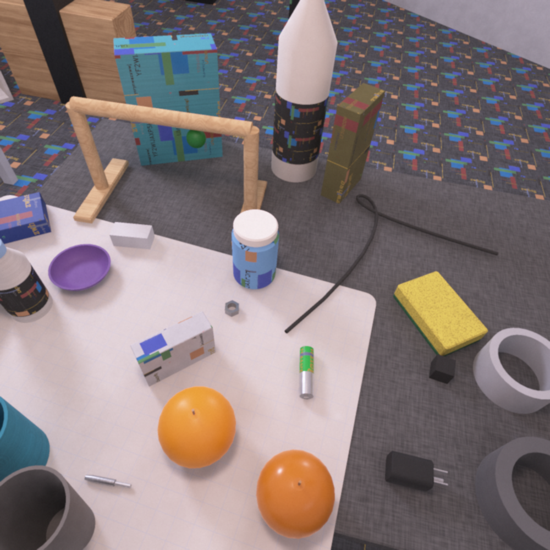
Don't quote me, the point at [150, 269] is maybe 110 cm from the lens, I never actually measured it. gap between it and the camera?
Depth: 62.2 cm.
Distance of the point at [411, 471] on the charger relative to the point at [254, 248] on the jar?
Somewhere around 31.5 cm.
